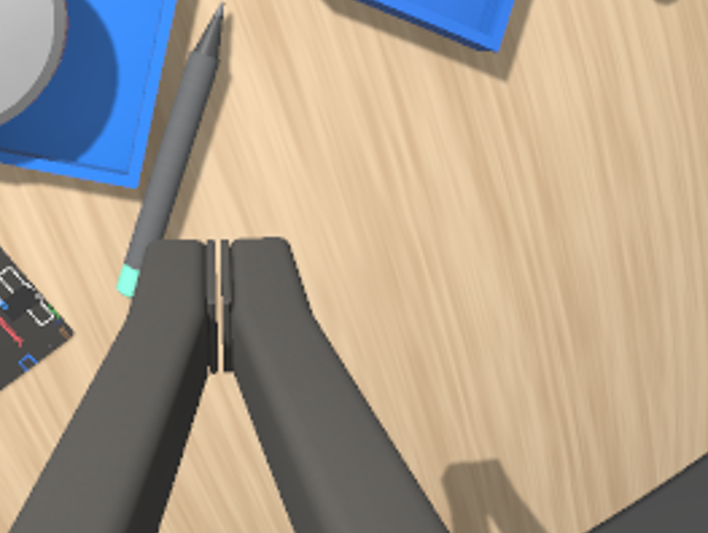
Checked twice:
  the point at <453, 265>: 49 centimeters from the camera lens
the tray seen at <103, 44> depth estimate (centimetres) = 37.6
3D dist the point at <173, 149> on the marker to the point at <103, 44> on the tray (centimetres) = 6.8
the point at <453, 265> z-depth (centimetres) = 49
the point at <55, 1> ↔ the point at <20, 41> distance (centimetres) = 2.5
